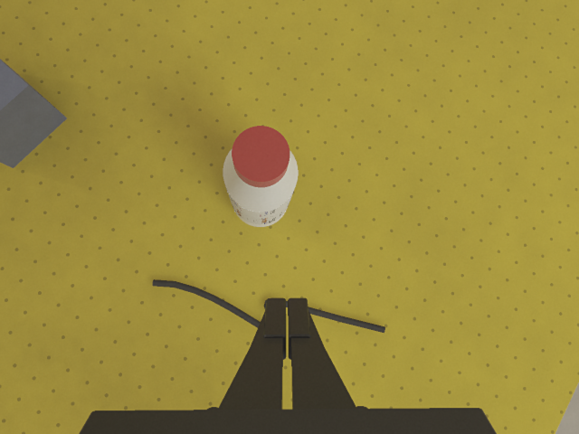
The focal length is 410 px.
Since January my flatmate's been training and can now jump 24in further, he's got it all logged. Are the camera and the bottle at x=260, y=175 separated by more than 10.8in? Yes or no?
no
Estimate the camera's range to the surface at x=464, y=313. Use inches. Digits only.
12.8
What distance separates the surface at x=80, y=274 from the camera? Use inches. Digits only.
12.1
